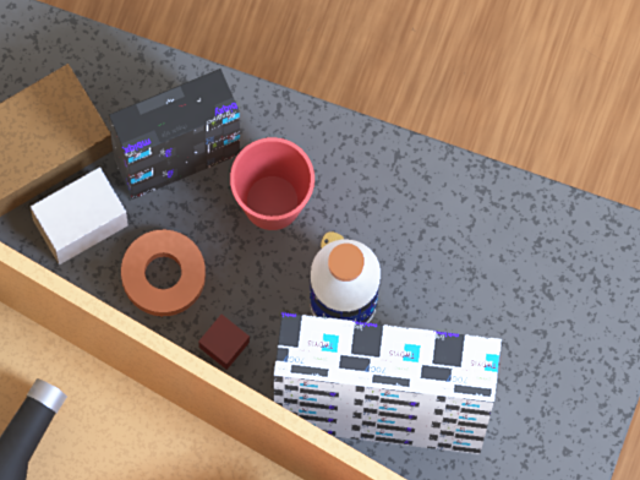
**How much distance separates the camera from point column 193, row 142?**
4.36 m.

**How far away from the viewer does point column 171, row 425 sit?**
4.43 m.

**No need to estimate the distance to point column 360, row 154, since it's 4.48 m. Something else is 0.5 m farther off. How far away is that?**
4.98 m.

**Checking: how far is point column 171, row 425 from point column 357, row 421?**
0.18 m.

